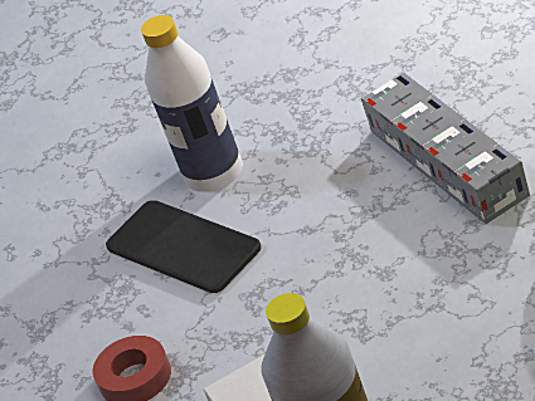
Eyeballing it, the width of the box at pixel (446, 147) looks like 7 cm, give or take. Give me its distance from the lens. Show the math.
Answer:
Actual span ≈ 6.1 cm
Edges: (423, 174), (466, 121)
Span in pixels = √((466 - 423)² + (174 - 121)²) = 68 px
Focal length ≈ 2150 px
Depth = focal length · actual span / span in pixels = 2150 · 6.1 / 68 = 192.9 cm
